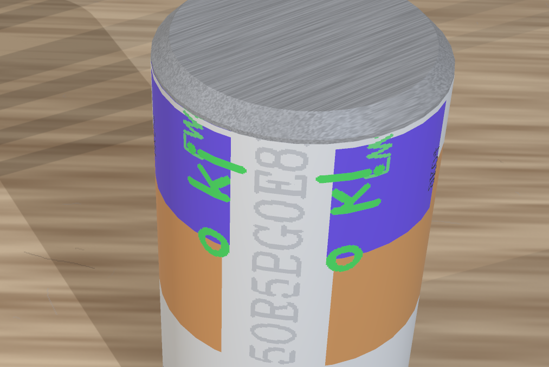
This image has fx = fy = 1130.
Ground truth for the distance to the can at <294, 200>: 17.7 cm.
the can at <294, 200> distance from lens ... 17.7 cm
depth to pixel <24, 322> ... 26.4 cm
